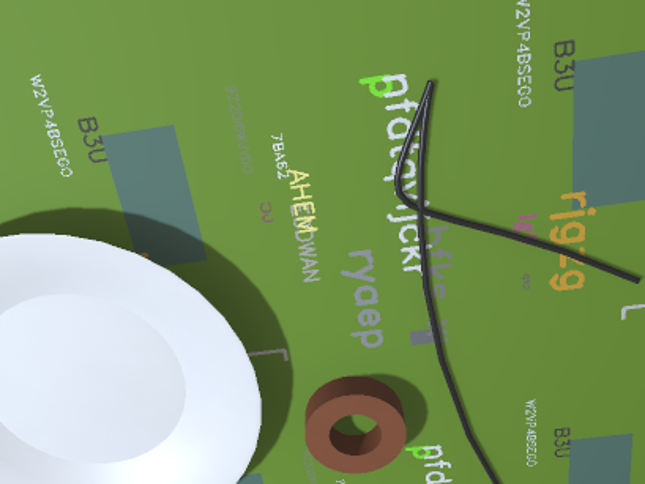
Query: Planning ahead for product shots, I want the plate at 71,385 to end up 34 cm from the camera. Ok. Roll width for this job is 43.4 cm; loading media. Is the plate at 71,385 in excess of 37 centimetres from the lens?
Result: Yes
